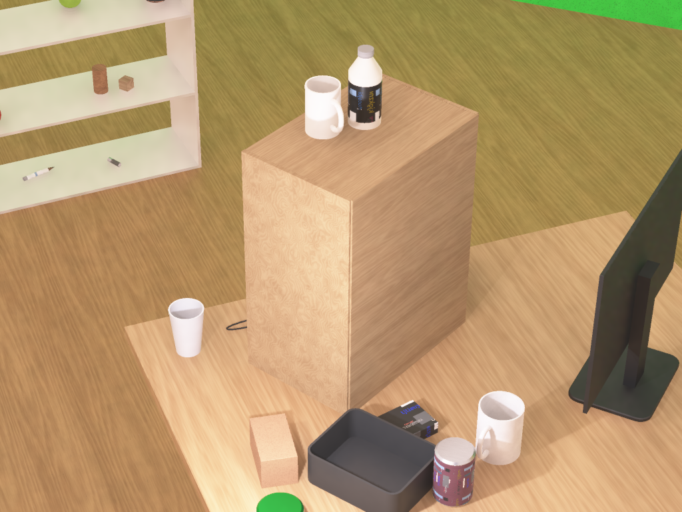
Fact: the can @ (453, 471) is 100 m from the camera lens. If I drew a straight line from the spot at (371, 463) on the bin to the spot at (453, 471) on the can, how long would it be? 0.2 m
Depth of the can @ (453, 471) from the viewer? About 2.9 m, going by the photo. Is 100 m a typo?
